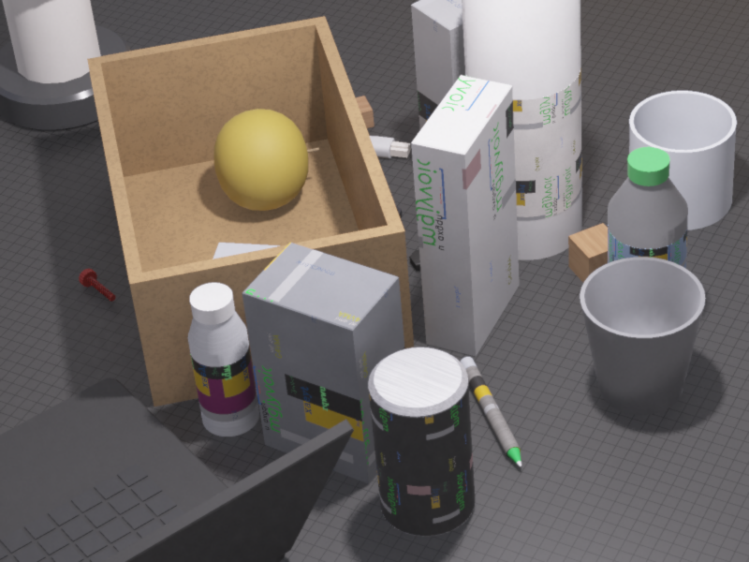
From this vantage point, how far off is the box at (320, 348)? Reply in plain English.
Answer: Looks like 4.4 feet.
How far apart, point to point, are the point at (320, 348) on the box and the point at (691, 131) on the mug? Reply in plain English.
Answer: Estimated: 1.5 feet.
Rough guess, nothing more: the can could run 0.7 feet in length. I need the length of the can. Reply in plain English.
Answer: It's 0.4 feet long.
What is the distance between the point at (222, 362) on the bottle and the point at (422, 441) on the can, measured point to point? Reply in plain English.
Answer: It's about 0.6 feet.
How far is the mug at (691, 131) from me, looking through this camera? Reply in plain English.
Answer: It's roughly 5.3 feet from the lens.
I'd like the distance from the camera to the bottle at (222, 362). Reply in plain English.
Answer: Looks like 4.6 feet.
